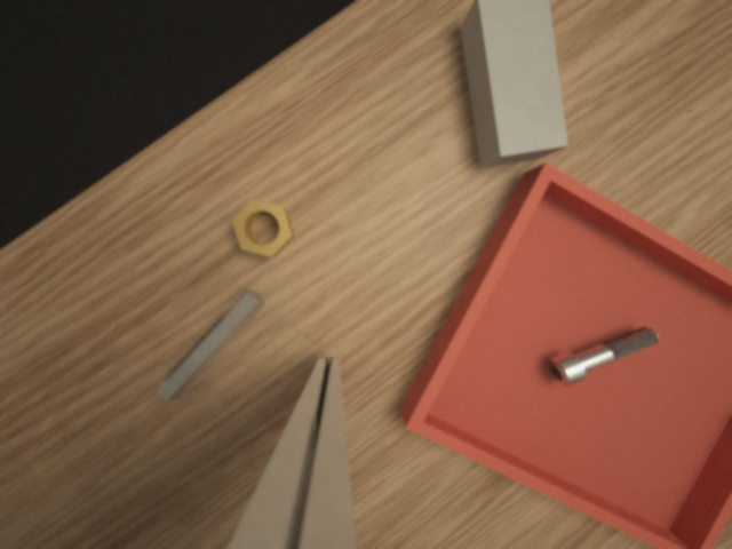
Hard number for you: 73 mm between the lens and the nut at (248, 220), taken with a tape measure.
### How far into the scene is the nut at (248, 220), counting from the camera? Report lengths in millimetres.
The depth of the nut at (248, 220) is 73 mm.

